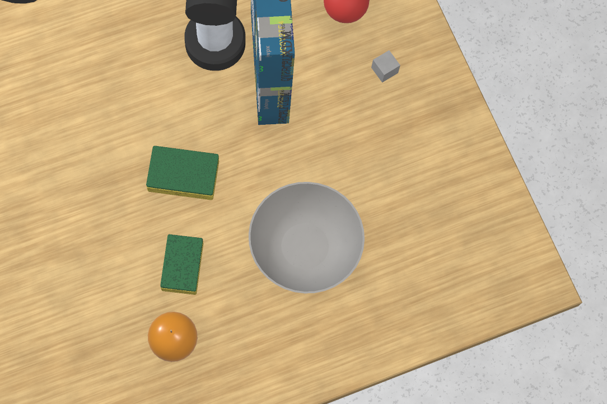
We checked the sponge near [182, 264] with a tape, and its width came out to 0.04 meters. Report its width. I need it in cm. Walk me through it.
True size = 4.0 cm, as given
No estimate is needed, so the answer is 4.0 cm.
